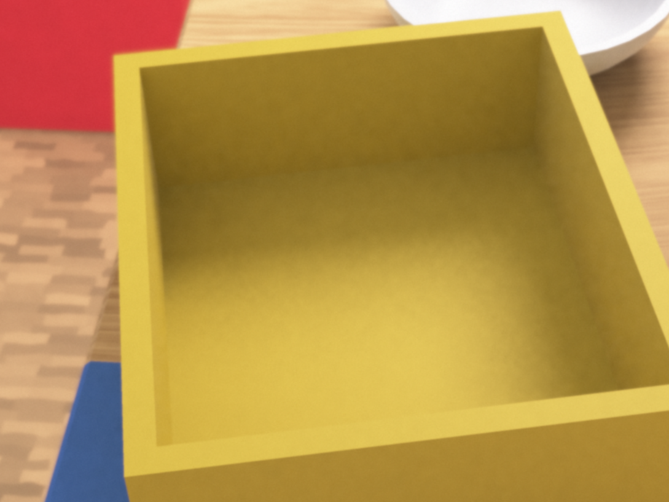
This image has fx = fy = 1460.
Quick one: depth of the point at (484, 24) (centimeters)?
Around 40.2 cm
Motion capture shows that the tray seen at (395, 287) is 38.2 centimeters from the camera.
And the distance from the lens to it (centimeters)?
38.2 cm
